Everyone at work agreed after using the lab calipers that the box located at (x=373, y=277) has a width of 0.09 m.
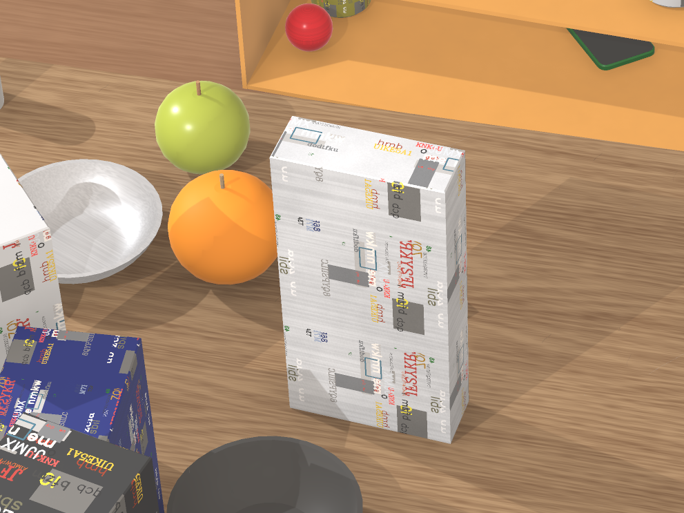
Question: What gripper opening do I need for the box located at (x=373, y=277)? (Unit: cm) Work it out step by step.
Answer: True size = 9.0 cm (given)
No estimate is needed, so the answer is 9.0 cm.
